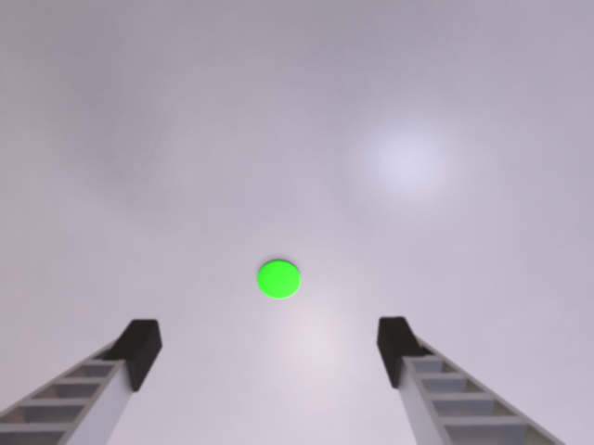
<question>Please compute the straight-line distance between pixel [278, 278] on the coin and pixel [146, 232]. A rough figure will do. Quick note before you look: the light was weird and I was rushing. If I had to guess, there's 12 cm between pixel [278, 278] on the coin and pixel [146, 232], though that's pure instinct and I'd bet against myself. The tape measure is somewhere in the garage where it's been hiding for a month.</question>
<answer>7 cm</answer>
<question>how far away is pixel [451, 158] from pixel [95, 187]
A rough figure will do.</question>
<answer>18 cm</answer>
